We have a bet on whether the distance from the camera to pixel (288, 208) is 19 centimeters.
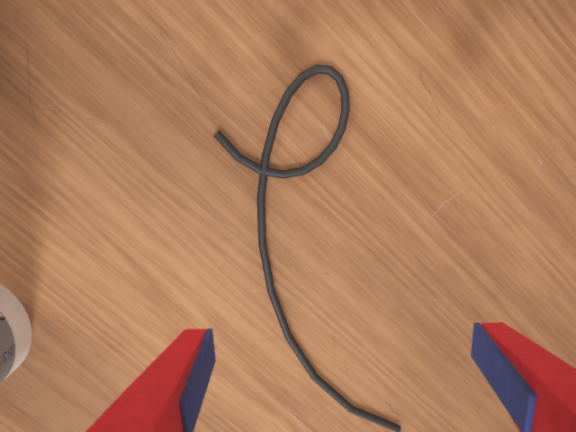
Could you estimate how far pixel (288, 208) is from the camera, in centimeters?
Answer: 22 centimeters
